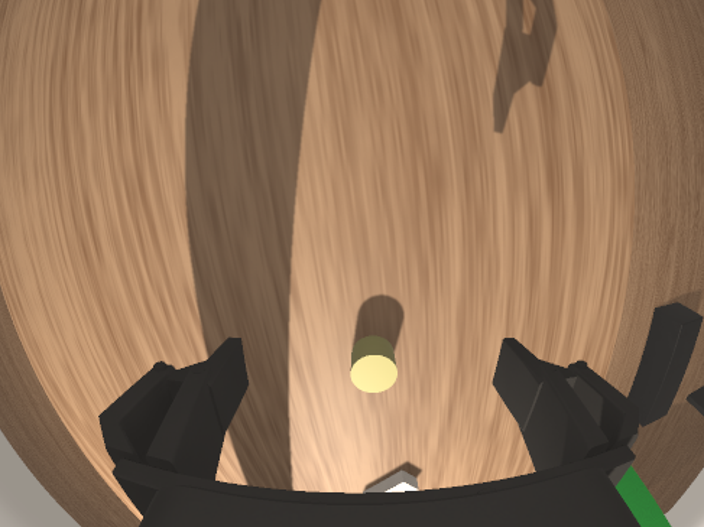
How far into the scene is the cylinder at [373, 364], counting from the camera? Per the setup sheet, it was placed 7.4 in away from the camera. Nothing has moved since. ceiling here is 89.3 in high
7.4 in
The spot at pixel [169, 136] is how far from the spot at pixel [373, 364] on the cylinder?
approx. 8.1 in
